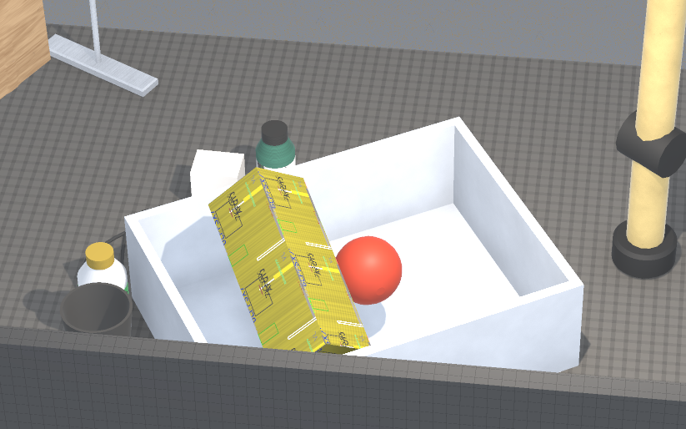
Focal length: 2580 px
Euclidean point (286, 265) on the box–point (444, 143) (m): 0.33
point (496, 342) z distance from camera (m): 2.69
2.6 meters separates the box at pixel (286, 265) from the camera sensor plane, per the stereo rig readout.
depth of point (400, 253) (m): 2.85
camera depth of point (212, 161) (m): 2.89
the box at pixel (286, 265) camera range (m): 2.6
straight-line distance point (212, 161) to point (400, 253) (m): 0.24
